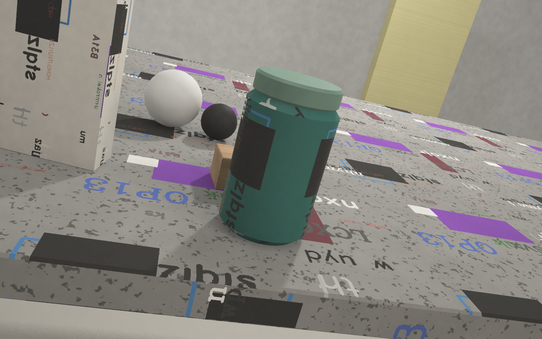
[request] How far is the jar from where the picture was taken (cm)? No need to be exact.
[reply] 31cm.
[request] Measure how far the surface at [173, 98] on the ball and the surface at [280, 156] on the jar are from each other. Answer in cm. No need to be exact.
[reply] 25cm.
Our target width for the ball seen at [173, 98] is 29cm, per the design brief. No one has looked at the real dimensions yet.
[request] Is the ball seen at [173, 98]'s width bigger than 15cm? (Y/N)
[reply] N.
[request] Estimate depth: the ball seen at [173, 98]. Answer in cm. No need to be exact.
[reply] 52cm.
